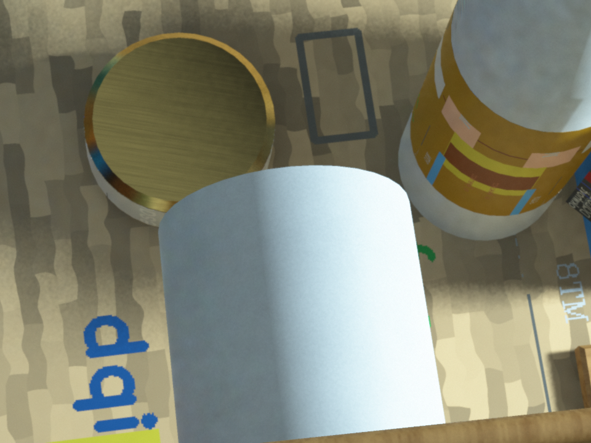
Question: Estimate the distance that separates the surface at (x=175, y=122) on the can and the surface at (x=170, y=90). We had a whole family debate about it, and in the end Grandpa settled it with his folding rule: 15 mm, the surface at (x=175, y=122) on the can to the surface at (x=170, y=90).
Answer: 15 mm

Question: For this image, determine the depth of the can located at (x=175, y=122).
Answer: 729 mm

